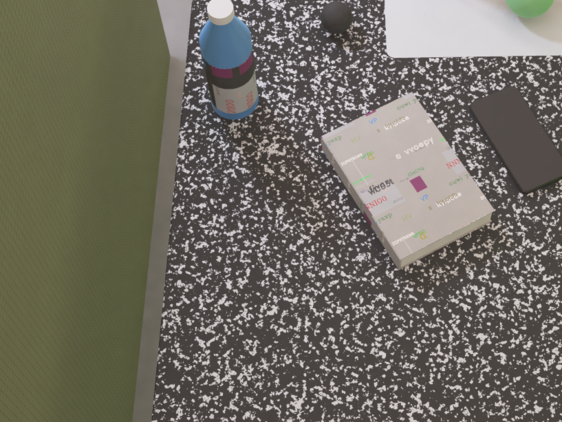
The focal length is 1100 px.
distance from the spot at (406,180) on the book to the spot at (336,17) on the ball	0.25 m
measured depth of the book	1.34 m
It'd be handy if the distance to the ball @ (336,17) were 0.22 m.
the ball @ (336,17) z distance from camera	1.44 m
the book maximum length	0.2 m
